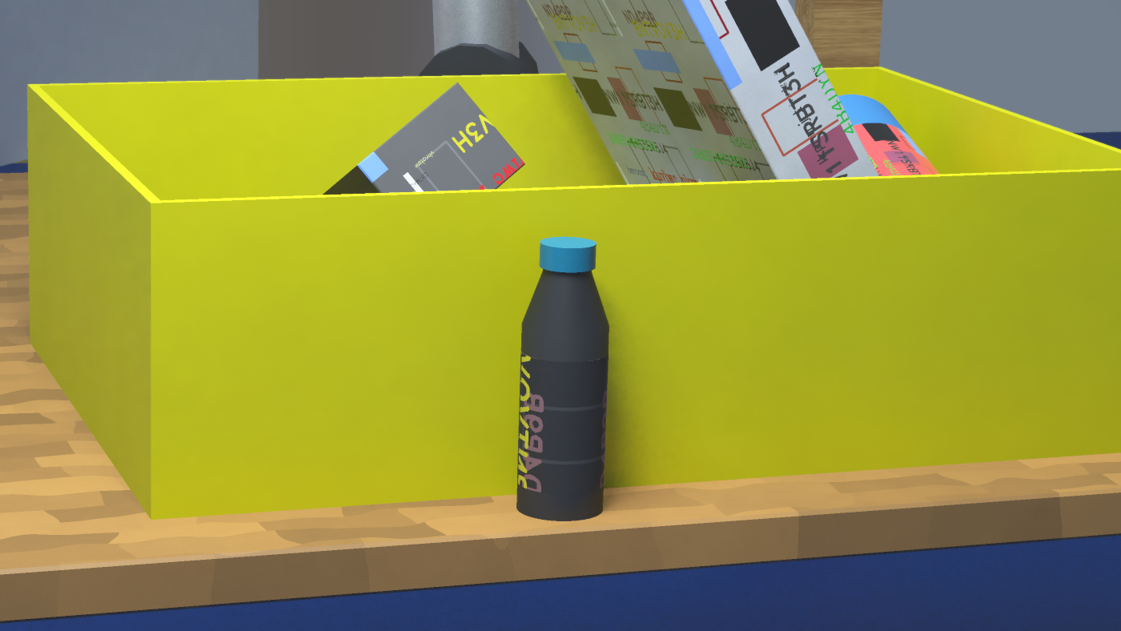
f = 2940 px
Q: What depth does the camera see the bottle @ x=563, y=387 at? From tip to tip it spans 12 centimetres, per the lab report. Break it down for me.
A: True size = 12.0 cm, as given
Edge pixels: (559, 521), (568, 237)
Size in pixels = √((568 − 559)² + (521 − 237)²) = 284 px
Depth = focal length × true size ÷ size in pixels = 2940 × 12.0 ÷ 284 = 124.2 cm
